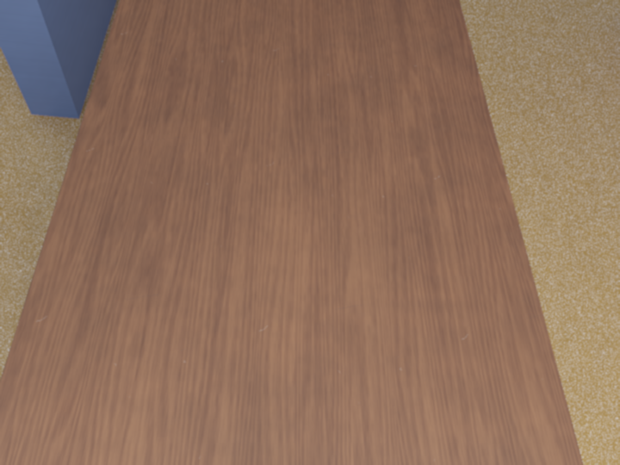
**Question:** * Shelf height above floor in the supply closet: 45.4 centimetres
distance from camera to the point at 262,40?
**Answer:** roughly 68.5 centimetres

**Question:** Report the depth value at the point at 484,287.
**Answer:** roughly 52.8 centimetres

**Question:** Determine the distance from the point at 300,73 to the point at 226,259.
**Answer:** roughly 29.2 centimetres

